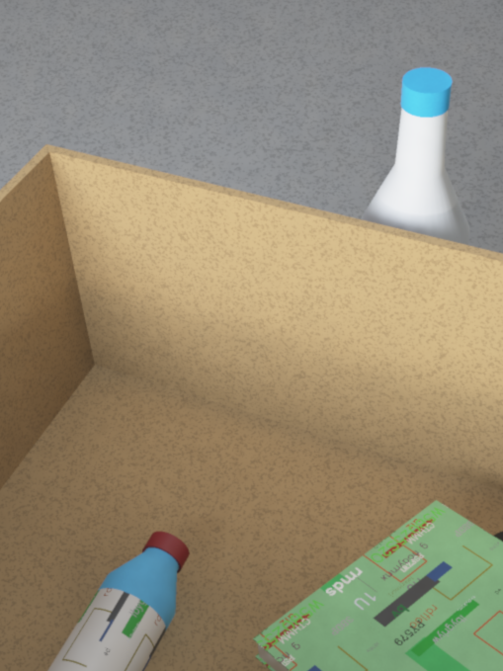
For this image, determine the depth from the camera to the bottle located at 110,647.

around 643 millimetres

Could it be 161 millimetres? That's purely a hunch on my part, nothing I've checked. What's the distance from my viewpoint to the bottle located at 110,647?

around 643 millimetres

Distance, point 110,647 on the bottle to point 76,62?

around 2246 millimetres

